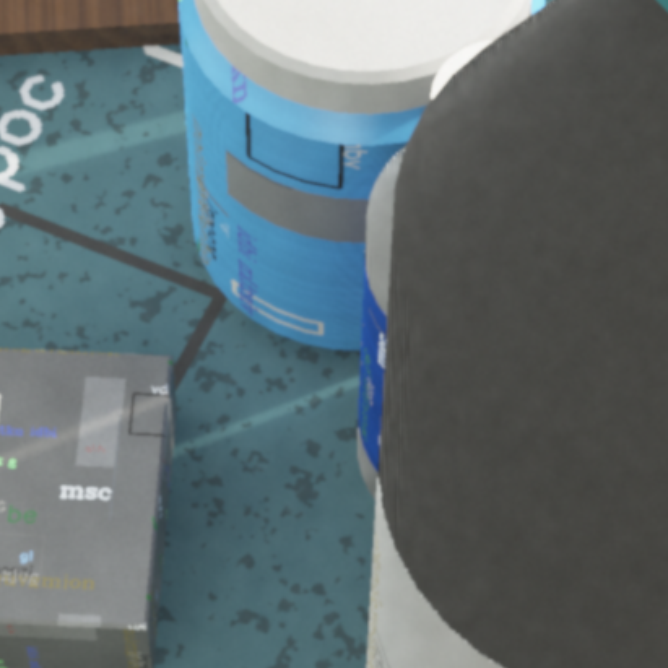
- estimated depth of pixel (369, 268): 0.531 metres
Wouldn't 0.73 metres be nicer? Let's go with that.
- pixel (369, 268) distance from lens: 0.531 metres
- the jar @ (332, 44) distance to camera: 0.534 metres
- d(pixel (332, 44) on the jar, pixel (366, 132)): 0.022 metres
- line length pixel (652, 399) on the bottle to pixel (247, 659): 0.261 metres
